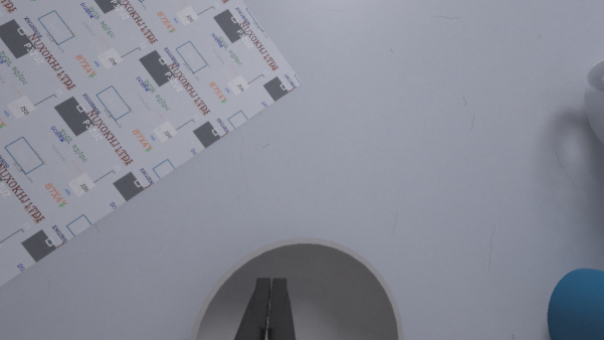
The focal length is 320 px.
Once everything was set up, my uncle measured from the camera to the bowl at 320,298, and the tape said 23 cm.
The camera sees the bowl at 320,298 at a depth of 23 cm.
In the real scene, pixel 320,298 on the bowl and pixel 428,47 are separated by 23 cm, point to point.
